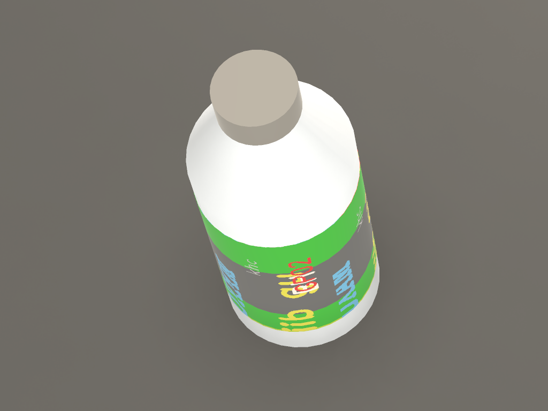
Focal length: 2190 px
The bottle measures 6 cm across.
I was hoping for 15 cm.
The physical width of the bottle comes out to 6 cm.
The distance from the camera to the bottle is 76 cm.
